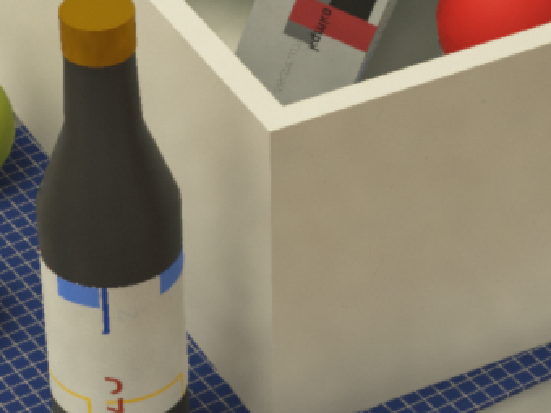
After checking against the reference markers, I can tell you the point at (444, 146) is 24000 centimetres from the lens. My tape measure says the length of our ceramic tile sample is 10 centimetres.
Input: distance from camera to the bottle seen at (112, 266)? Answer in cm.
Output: 107 centimetres
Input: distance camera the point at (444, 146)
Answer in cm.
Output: Roughly 112.2 centimetres. The 24000 centimetres figure must have the wrong number or unit.
